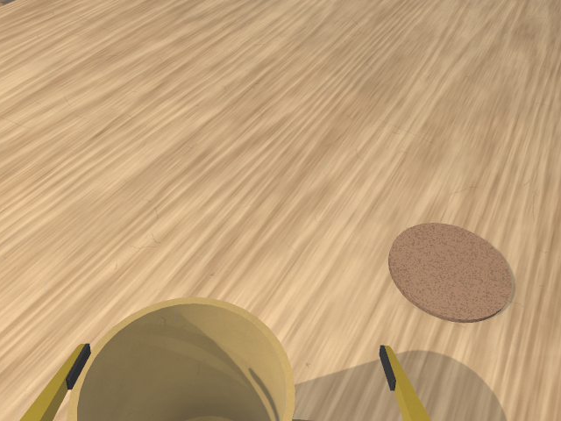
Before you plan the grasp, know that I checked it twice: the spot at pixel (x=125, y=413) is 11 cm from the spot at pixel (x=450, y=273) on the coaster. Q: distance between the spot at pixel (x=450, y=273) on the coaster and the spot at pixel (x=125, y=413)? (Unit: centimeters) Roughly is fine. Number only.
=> 11
